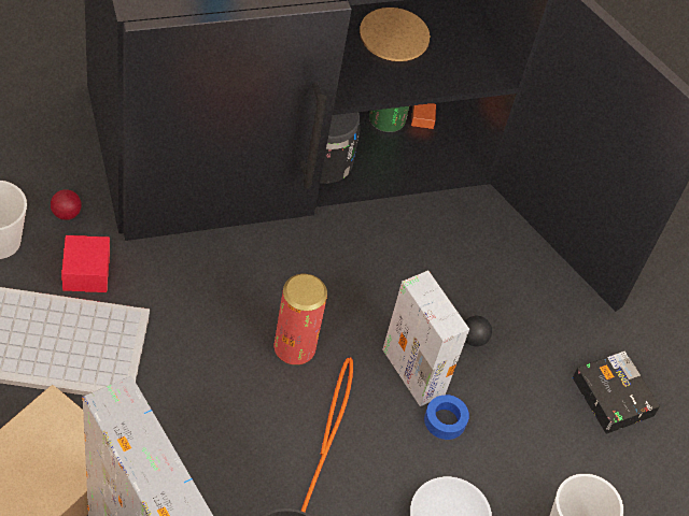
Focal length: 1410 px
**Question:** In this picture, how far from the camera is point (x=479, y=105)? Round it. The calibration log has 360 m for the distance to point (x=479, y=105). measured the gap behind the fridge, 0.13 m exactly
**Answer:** 360 m can't be right. It looks like about 2 m.

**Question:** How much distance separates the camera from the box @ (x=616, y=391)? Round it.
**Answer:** 1.8 m

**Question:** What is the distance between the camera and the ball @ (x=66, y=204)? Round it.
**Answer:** 1.8 m

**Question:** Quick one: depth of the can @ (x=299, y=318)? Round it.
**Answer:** 1.7 m

